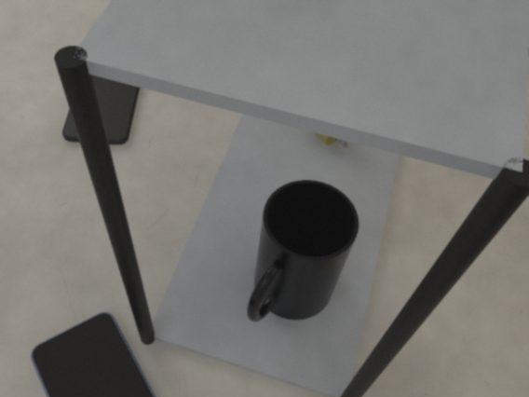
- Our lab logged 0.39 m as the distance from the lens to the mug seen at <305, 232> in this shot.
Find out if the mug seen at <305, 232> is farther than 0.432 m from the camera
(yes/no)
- No.
